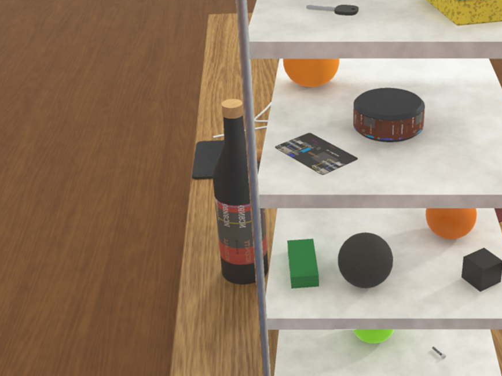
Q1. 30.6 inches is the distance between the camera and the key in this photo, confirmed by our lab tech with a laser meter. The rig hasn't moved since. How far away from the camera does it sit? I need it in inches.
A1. 30.6 inches

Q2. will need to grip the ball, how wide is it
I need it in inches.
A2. 2.5 inches

